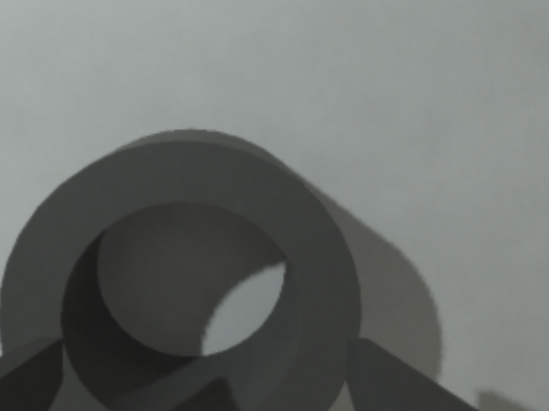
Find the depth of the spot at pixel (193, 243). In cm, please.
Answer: 21 cm.
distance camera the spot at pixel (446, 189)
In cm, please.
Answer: 21.7 cm.
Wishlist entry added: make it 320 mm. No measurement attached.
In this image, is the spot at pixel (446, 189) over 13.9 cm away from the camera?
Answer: Yes.
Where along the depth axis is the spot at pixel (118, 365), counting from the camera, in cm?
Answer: 19.3 cm.
